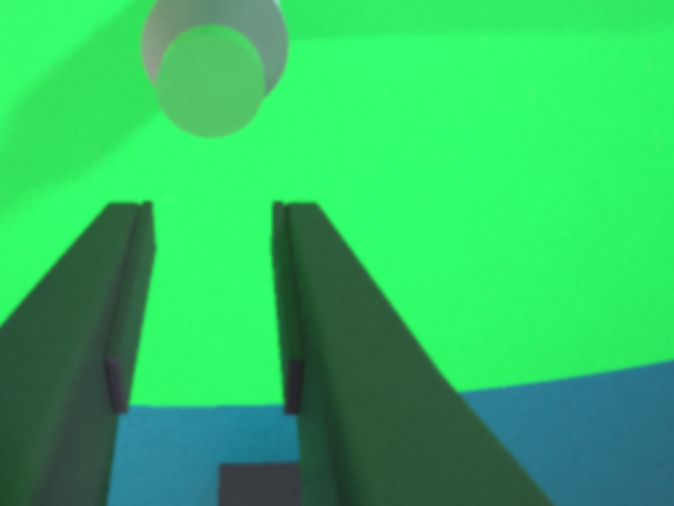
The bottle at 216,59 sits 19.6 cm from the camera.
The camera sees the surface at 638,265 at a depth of 51.6 cm.
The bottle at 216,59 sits 19.6 cm from the camera.
